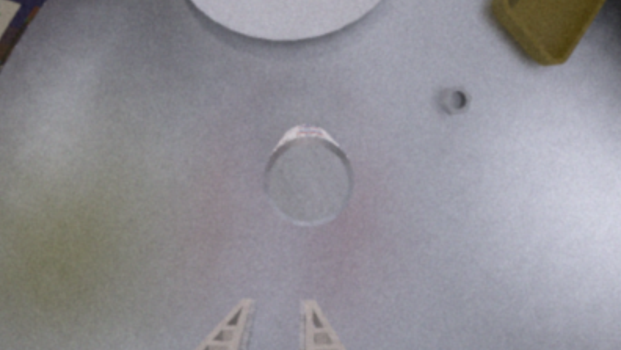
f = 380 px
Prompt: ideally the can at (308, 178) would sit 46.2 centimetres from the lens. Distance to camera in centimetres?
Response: 21.4

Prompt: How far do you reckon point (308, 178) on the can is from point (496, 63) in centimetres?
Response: 24.6

